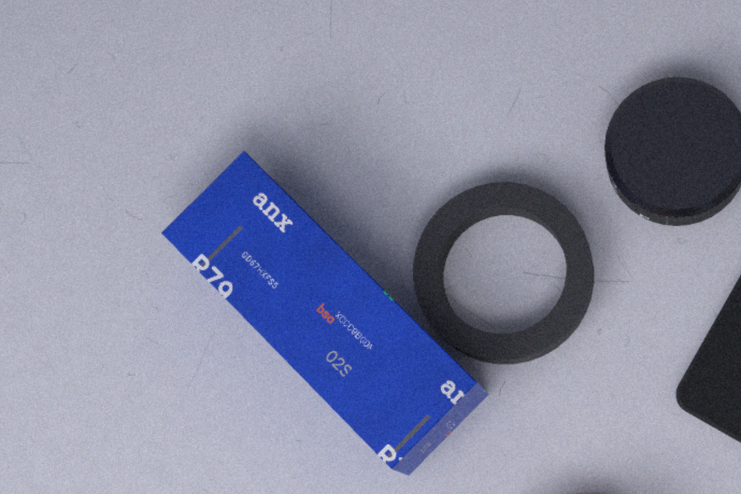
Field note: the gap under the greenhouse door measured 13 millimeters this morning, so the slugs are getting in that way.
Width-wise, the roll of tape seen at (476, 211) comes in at 107 millimeters.
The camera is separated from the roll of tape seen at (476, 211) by 1063 millimeters.
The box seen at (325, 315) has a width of 67 millimeters.
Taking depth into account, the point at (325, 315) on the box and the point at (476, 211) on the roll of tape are 116 millimeters apart.
